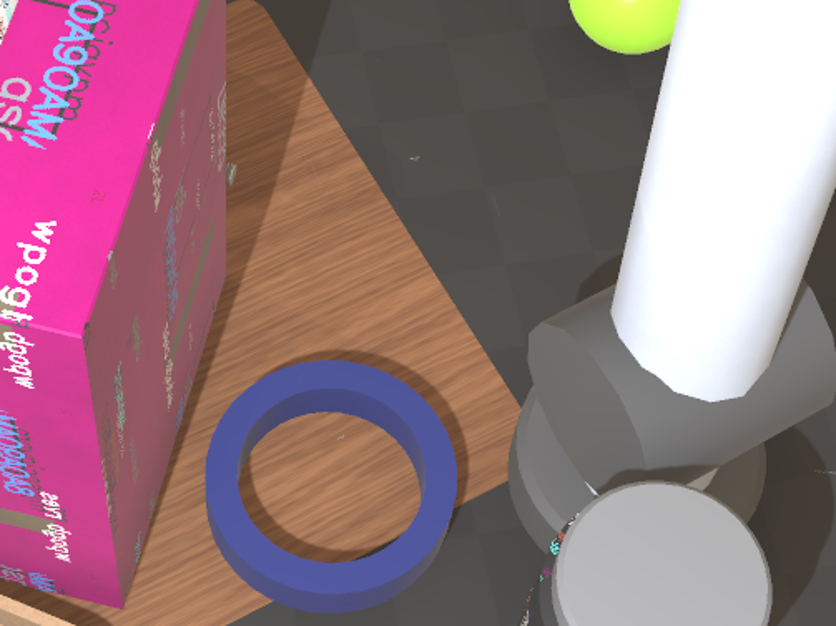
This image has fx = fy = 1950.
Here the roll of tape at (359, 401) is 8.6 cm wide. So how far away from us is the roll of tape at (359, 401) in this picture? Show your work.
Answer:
Real size ≈ 8.6 cm (given)
Edges: (205, 487), (456, 487)
Size in pixels = 456 - 205 = 251 px
Depth = focal length * real size / size in pixels = 1950 * 8.6 / 251 = 66.8 cm
